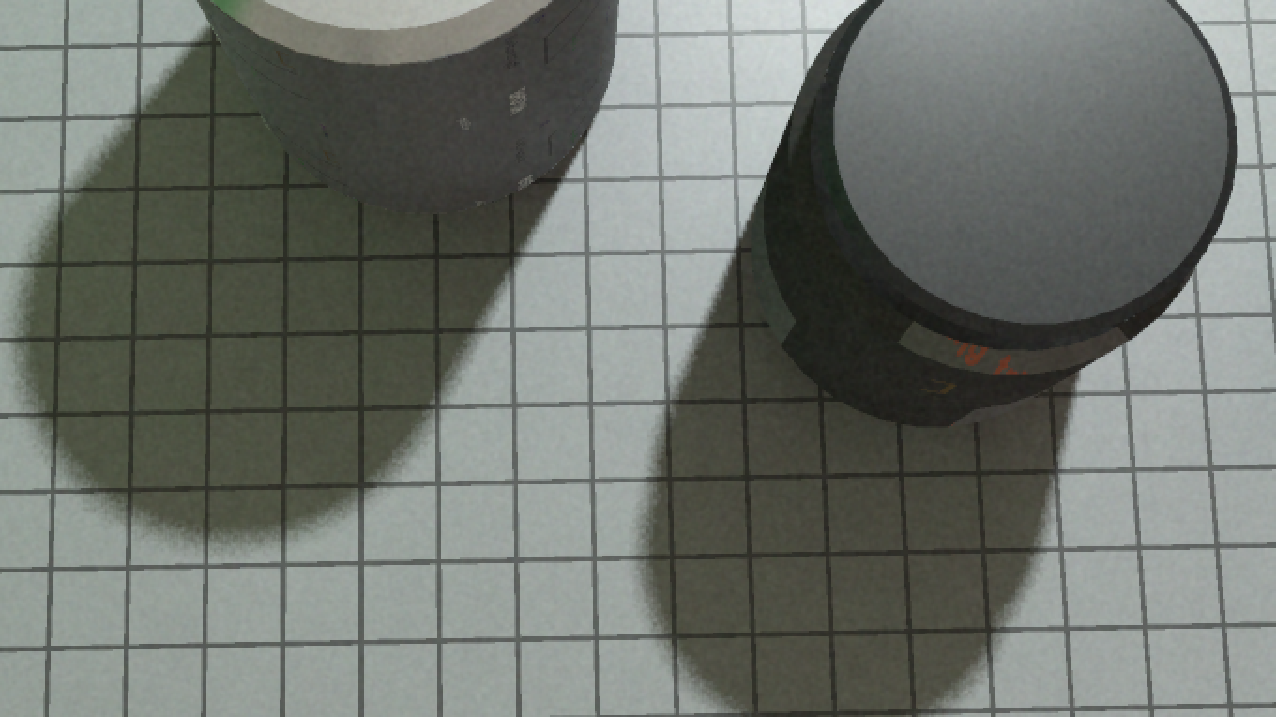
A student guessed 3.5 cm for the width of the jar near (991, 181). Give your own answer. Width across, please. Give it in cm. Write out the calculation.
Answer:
Distance from the camera ≈ 32.1 cm
Edges: (846, 19), (1123, 342)
Size in the image = √((1123 − 846)² + (342 − 19)²) = 426 px
Focal length ≈ 2090 px
Actual size = distance from the camera × size in the image ÷ focal length = 32.1 × 426 ÷ 2090 = 6.5 cm
